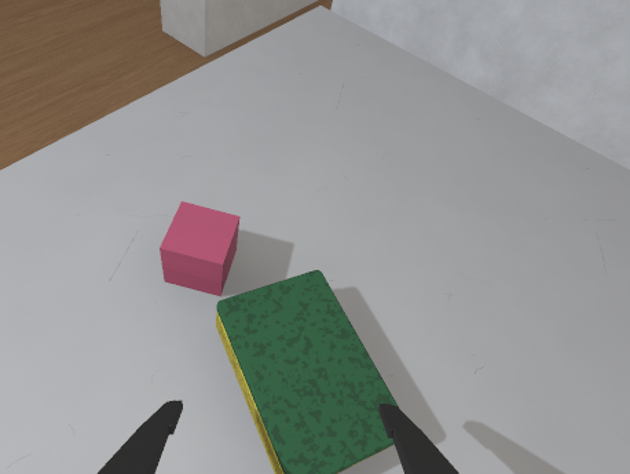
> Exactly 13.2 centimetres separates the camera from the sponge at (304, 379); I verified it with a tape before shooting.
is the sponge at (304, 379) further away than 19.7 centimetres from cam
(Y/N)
N.
